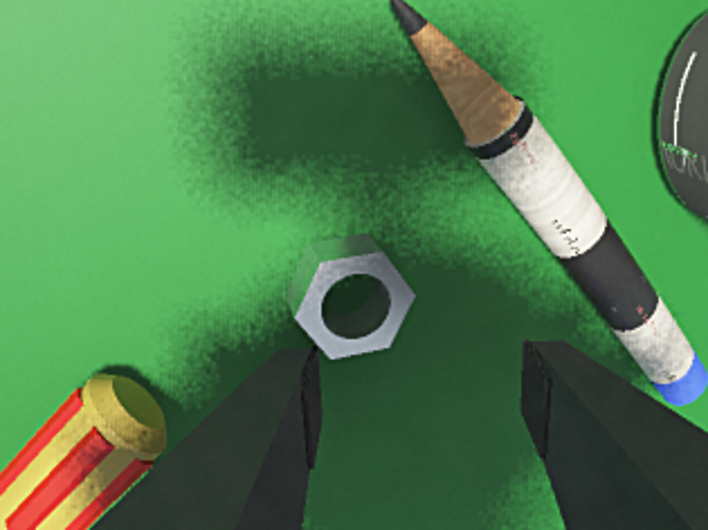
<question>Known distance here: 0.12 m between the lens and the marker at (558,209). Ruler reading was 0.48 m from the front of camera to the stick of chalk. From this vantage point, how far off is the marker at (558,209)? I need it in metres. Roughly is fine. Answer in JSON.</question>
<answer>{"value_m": 0.12}</answer>
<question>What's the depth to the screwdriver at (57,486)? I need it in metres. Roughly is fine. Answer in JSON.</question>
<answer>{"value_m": 0.11}</answer>
